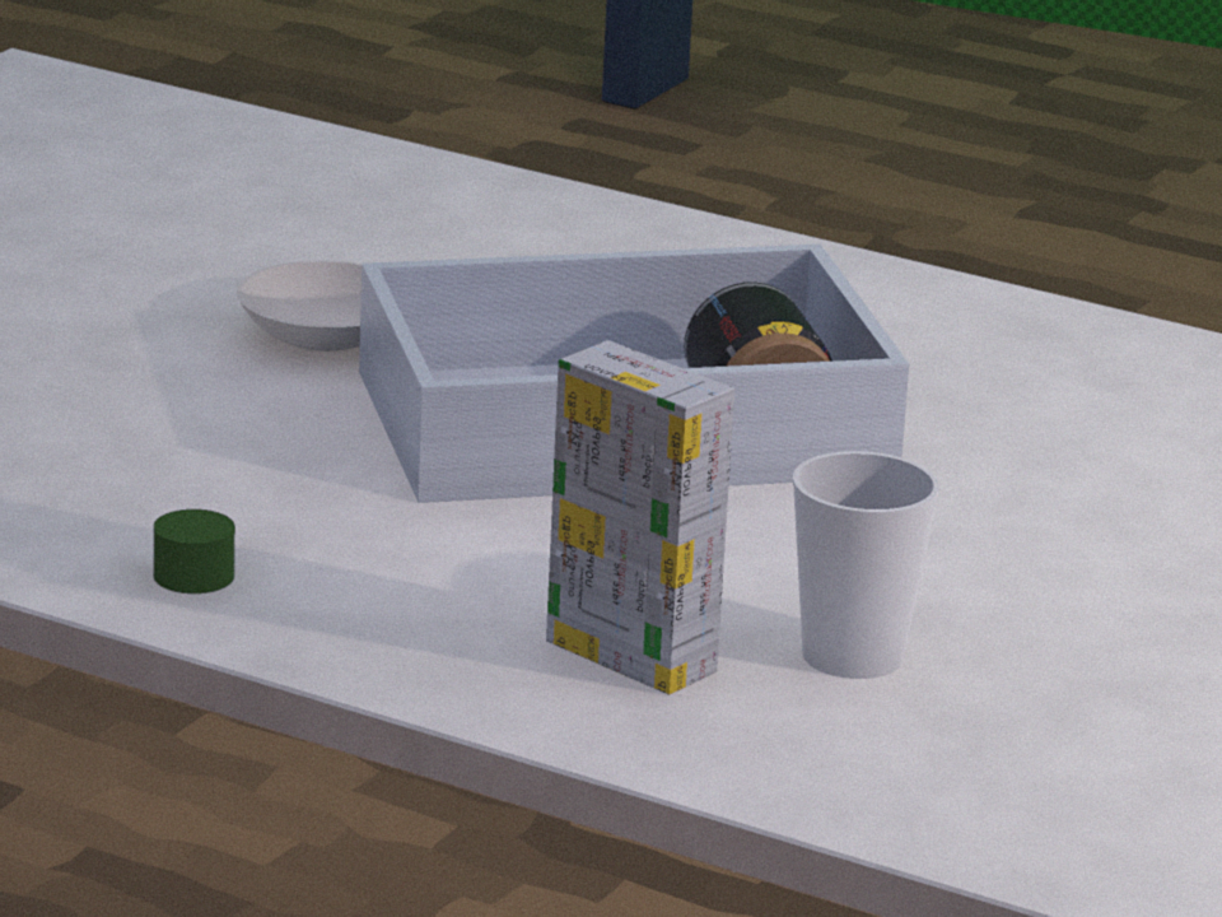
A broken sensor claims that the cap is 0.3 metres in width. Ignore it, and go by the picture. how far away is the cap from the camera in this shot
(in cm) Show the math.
Physical span ≈ 4.6 cm
Endpoints: (153, 550), (234, 550)
Span in the image = 234 - 153 = 81 px
Focal length ≈ 4420 px
Depth = focal length · physical span / span in the image = 4420 · 4.6 / 81 = 251.0 cm
